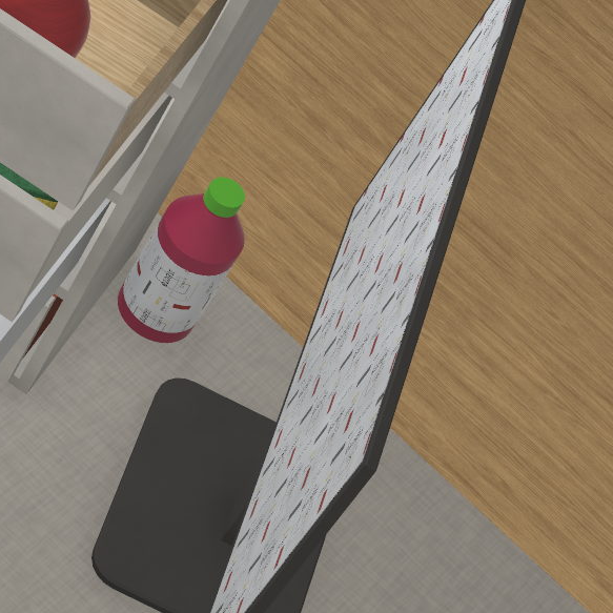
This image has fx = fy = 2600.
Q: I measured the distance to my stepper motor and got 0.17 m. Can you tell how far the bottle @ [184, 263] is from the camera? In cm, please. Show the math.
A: True size ≈ 6.7 cm
Opposite edges: (151, 235), (222, 280)
Size in the image = √((222 - 151)² + (280 - 235)²) = 84 px
Distance = focal length × true size / size in the image = 2600 × 6.7 / 84 = 207.4 cm
